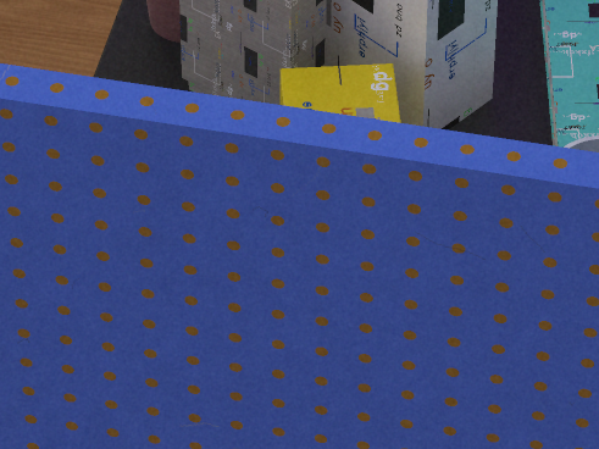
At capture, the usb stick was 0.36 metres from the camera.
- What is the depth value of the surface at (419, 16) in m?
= 2.09
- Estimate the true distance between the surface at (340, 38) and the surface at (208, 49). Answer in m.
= 0.08
